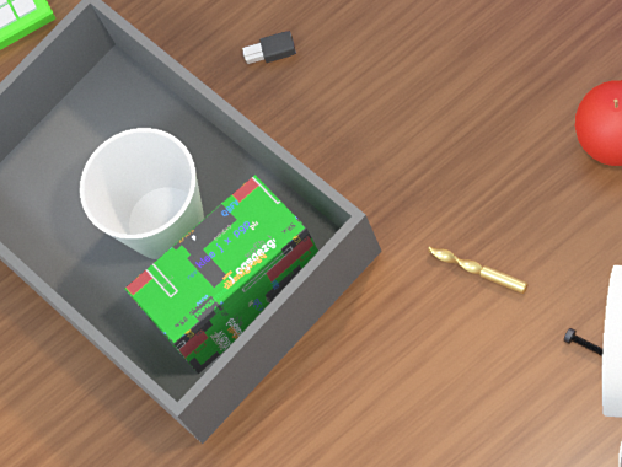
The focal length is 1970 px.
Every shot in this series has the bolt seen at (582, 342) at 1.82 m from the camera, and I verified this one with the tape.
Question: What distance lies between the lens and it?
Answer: 1.82 m

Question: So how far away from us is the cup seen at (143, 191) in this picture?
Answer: about 1.96 m

